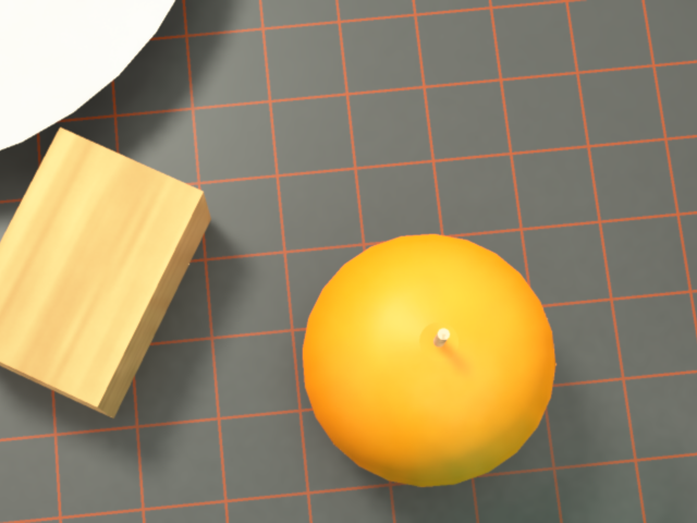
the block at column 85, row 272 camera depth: 0.321 metres.
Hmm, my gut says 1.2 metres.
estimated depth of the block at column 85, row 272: 0.321 metres.
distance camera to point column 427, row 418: 0.292 metres.
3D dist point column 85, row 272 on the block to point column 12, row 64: 0.067 metres.
